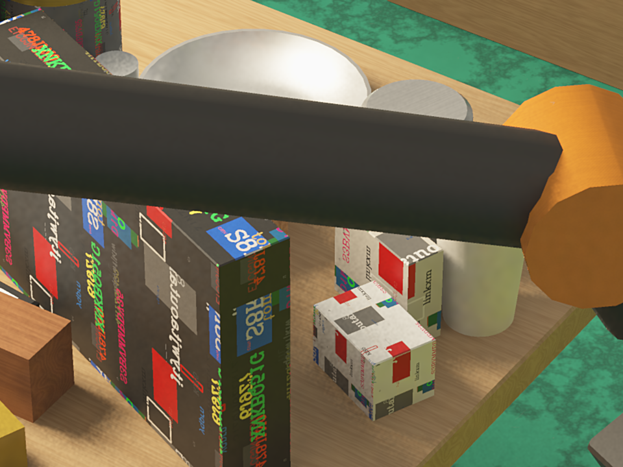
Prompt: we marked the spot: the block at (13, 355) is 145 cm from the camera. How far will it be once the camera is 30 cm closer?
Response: 115 cm

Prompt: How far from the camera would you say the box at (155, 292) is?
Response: 141 cm

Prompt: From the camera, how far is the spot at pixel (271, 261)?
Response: 136 cm

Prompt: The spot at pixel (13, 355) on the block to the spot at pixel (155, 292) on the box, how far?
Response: 9 cm

